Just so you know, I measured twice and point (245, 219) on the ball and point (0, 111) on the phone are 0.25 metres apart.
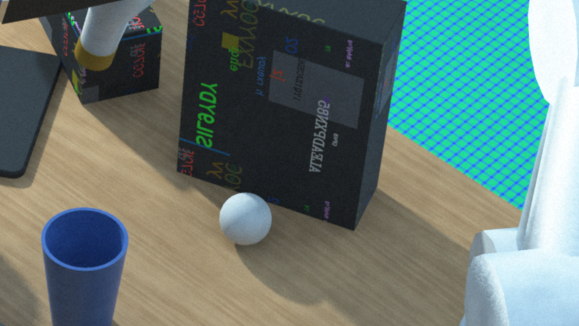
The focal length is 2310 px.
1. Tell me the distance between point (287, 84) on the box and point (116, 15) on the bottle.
about 0.19 metres
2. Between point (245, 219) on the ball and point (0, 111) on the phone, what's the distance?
0.25 metres
